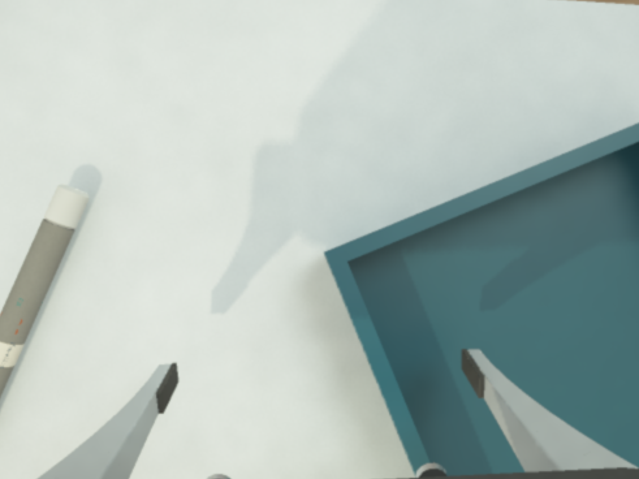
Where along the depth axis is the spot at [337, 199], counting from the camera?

around 169 mm

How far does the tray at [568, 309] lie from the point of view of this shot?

around 165 mm

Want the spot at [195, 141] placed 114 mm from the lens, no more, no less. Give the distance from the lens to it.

around 169 mm

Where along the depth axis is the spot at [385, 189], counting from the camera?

around 169 mm

